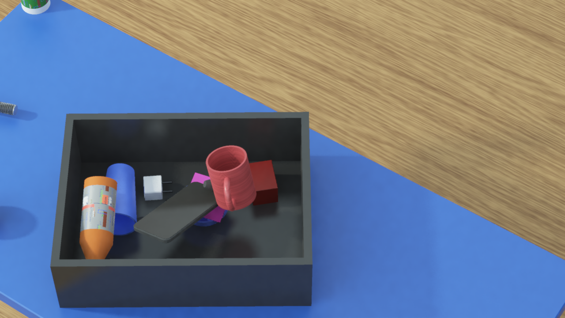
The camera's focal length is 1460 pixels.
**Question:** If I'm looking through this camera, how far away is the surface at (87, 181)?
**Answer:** The distance from the camera to the surface at (87, 181) is 2.33 meters.

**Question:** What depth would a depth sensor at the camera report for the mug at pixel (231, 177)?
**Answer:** The mug at pixel (231, 177) is at a depth of 2.28 meters.

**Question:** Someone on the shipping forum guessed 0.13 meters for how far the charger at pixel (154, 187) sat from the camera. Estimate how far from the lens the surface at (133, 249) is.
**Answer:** The camera sees the surface at (133, 249) at a depth of 2.38 meters.

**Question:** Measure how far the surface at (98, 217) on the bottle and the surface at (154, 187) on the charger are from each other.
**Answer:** The distance from the surface at (98, 217) on the bottle to the surface at (154, 187) on the charger is 0.16 meters.

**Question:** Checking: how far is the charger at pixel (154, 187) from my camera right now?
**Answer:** In camera coordinates, the charger at pixel (154, 187) has a depth of 2.43 meters.

